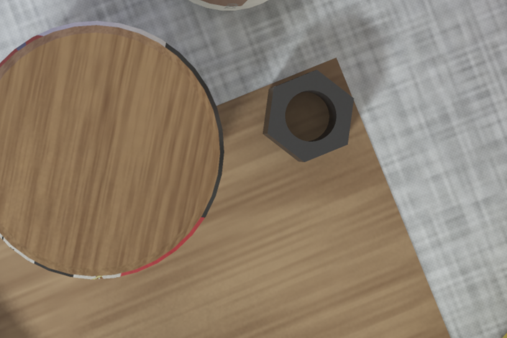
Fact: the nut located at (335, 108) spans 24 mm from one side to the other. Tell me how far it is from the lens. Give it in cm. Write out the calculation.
Actual size ≈ 2.4 cm, as given
Edge pixels: (264, 134), (353, 98)
Apparent size = √((353 - 264)² + (134 - 98)²) = 96 px
Focal length ≈ 1310 px
Depth = focal length × actual size / apparent size = 1310 × 2.4 / 96 = 32.8 cm
